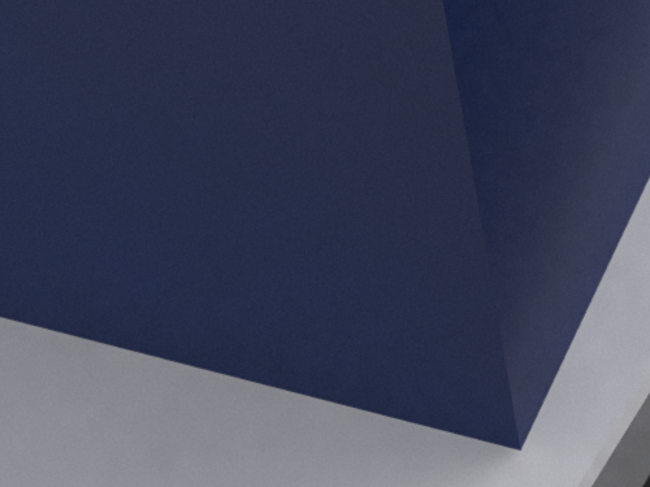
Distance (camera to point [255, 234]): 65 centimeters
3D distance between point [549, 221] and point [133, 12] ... 10.9 centimeters.
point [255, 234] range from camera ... 65 centimeters.
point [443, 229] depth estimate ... 62 centimeters.
